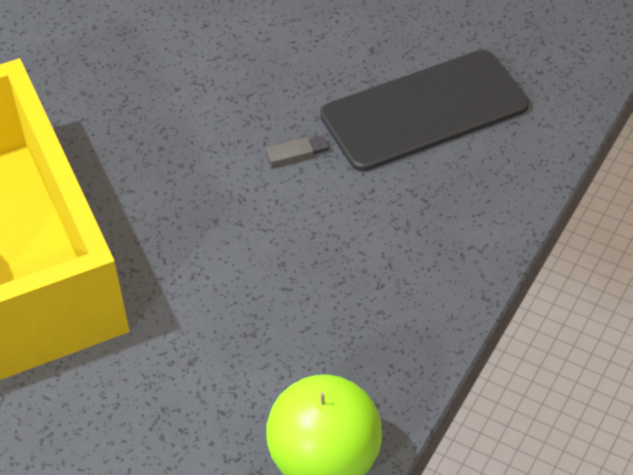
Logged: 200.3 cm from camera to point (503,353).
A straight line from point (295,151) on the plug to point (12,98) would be 20.3 cm long.
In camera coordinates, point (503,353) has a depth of 200.3 cm.
